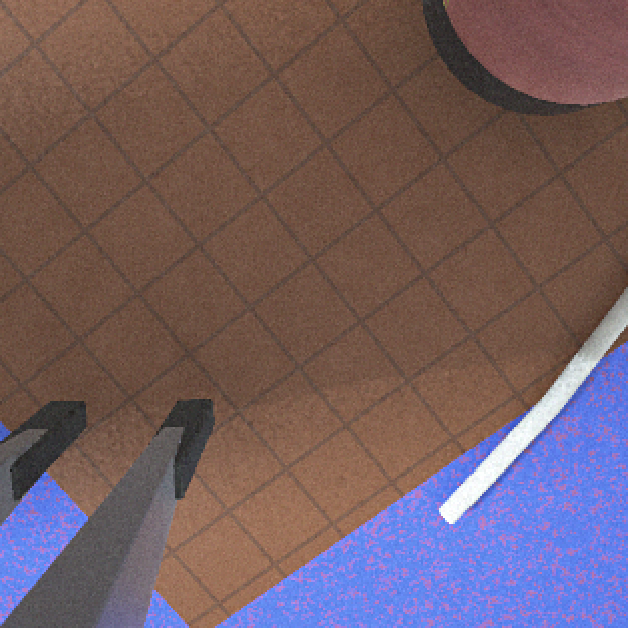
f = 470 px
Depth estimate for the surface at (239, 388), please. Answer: 120 millimeters
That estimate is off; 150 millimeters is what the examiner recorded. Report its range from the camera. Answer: 150 millimeters
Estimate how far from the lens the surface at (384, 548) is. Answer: 164 millimeters
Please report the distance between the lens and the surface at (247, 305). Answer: 143 millimeters
